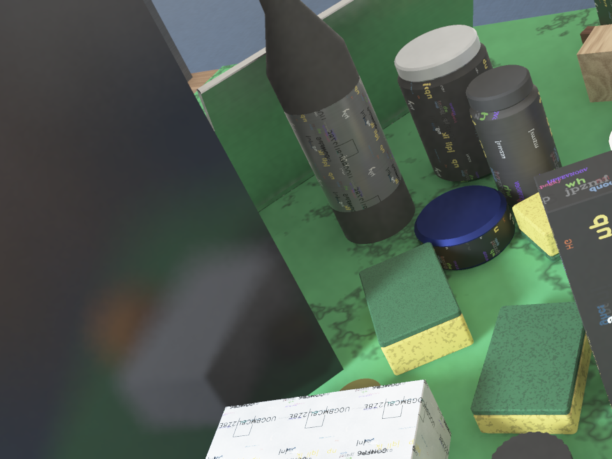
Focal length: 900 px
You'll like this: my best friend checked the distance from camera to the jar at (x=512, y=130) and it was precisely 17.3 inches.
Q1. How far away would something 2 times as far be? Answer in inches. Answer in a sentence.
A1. That comes to 34.6 inches.

